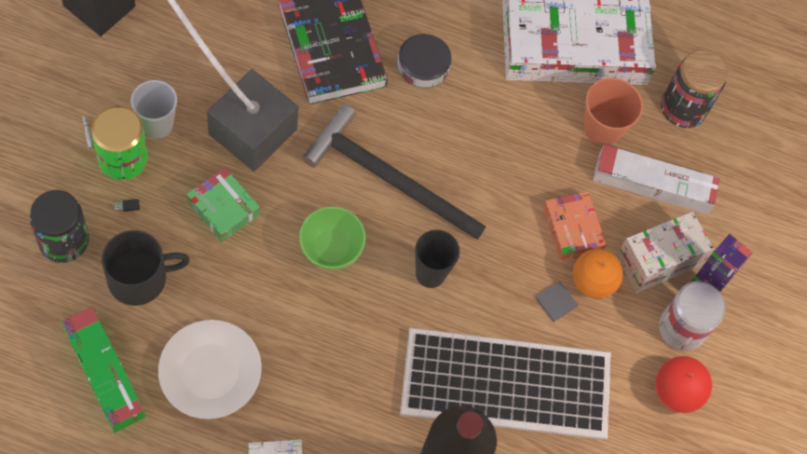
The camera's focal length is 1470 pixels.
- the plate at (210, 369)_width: 14 centimeters
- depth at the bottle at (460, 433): 181 centimeters
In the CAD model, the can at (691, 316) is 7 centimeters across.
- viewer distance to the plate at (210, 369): 204 centimeters
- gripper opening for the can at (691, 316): 7 centimeters
